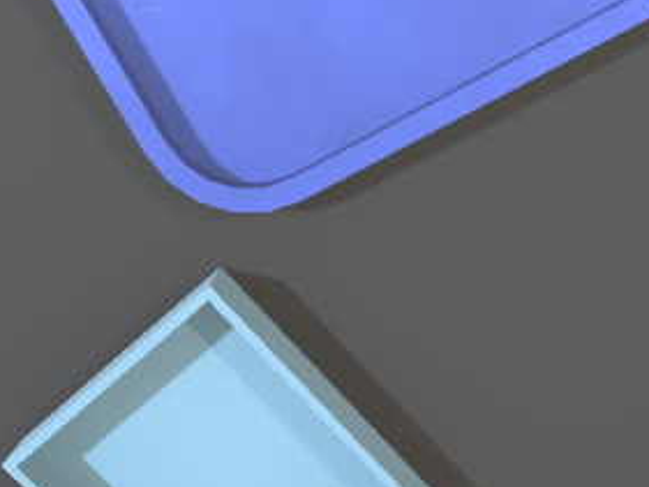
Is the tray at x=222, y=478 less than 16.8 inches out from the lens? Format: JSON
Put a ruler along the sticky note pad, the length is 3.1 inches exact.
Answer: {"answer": true}
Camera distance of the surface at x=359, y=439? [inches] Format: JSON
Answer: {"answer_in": 13}
